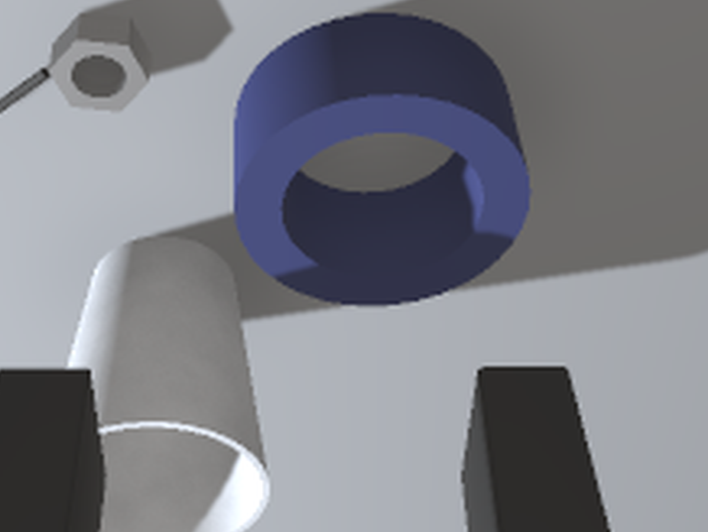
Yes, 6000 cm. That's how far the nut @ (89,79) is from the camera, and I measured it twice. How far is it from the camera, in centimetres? Roughly 49.5 cm. The 6000 cm figure must have the wrong number or unit.
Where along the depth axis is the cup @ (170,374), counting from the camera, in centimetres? ~50.9 cm
